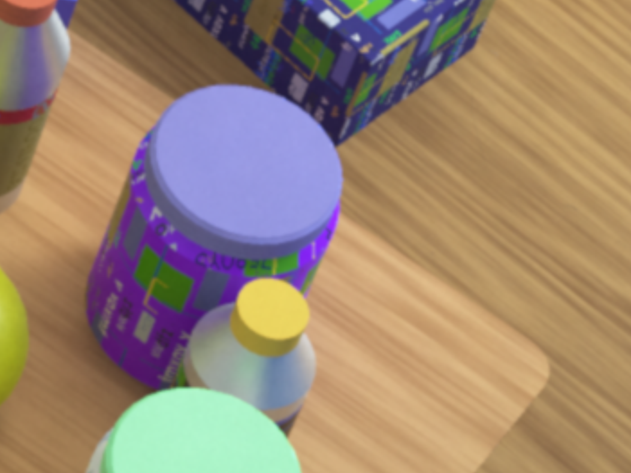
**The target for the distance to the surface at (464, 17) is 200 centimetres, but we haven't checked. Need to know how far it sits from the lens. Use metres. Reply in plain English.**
The camera is separated from the surface at (464, 17) by 2.43 meters.

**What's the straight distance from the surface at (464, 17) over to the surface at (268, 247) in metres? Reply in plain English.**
The vector from the surface at (464, 17) to the surface at (268, 247) has a length of 0.24 meters.

